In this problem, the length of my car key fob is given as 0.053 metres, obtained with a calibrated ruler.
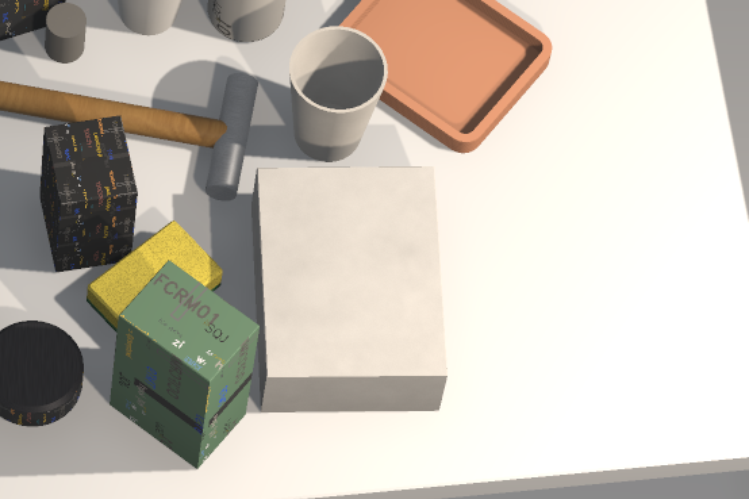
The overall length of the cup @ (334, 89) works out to 0.12 metres.
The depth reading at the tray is 4.33 metres.
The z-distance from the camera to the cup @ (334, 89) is 4.29 metres.
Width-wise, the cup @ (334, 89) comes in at 0.08 metres.
